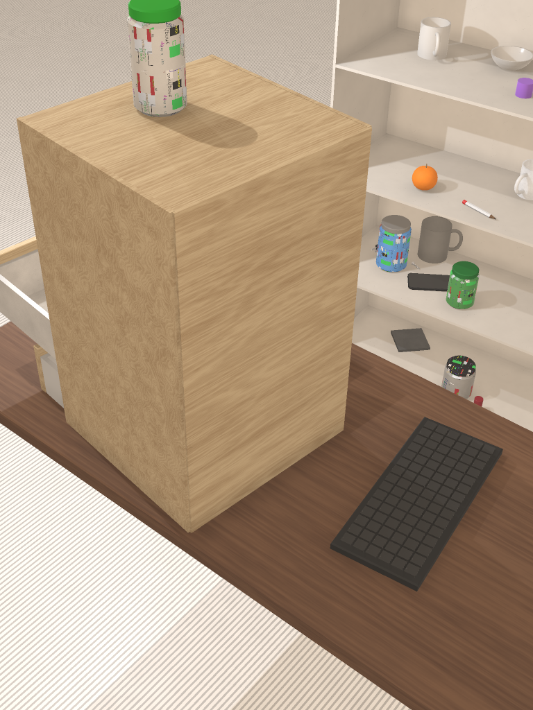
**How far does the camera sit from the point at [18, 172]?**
~370.4 centimeters.

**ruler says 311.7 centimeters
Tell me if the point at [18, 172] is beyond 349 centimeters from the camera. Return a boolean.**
False

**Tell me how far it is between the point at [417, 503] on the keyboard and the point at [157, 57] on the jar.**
~58.1 centimeters.

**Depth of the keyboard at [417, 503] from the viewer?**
~110.5 centimeters.

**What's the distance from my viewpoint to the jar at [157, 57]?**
~91.7 centimeters.

